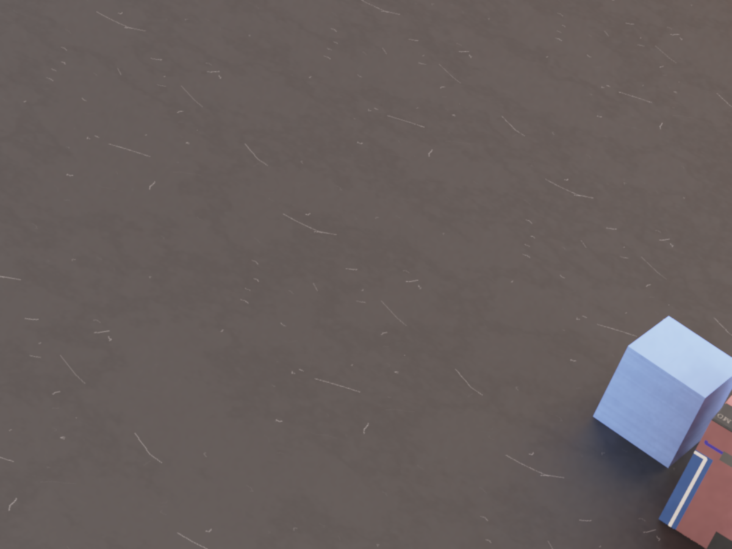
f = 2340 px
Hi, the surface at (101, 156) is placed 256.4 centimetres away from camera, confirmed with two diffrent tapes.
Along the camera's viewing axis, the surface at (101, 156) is 256.4 centimetres out.
